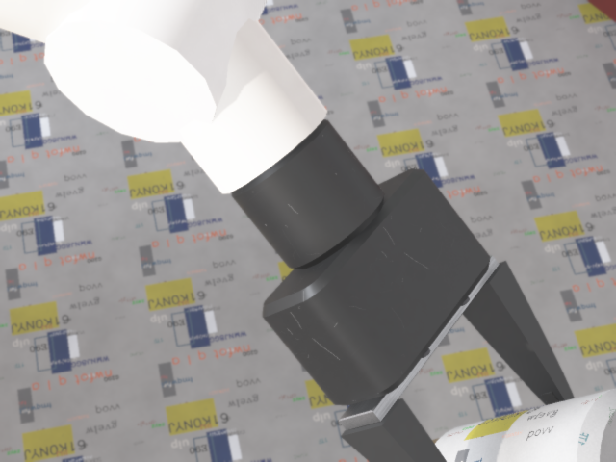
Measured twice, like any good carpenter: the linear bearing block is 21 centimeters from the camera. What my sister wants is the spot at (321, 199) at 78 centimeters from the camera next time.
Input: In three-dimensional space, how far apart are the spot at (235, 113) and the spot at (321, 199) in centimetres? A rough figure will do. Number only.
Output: 5
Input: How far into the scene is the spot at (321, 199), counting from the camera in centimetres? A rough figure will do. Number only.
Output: 51
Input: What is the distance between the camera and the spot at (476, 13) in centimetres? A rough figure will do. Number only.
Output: 204
